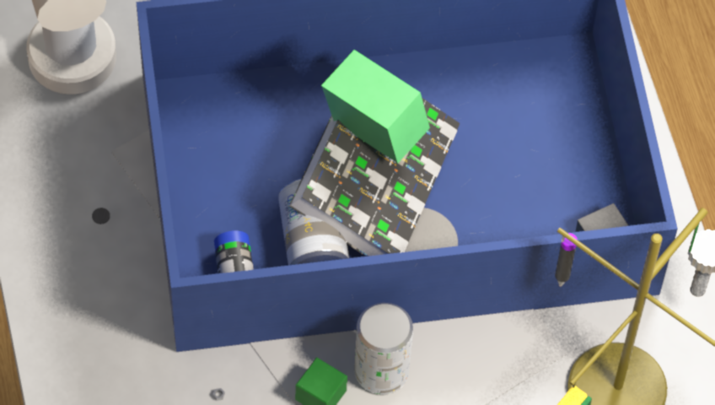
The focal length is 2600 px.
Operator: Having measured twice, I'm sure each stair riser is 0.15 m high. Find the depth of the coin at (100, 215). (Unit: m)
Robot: 3.2 m
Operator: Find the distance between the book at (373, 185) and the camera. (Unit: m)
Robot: 3.2 m
